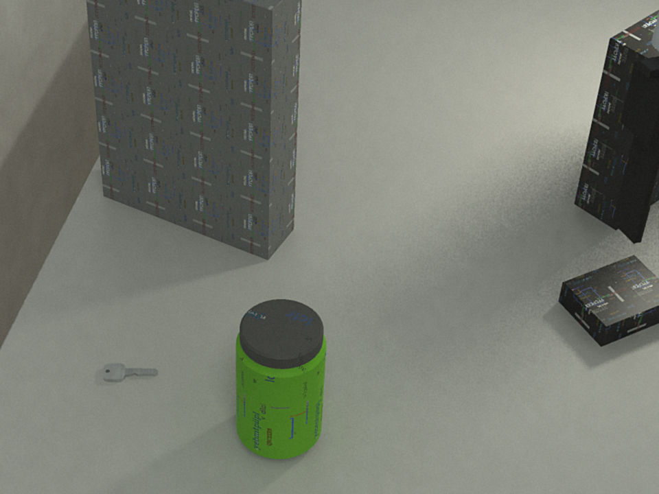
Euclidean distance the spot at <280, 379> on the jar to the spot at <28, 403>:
25.4 centimetres
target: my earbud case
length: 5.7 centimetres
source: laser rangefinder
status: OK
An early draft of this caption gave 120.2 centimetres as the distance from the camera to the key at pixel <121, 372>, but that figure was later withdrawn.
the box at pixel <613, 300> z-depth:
130 centimetres
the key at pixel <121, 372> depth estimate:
123.8 centimetres
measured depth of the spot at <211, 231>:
137.4 centimetres
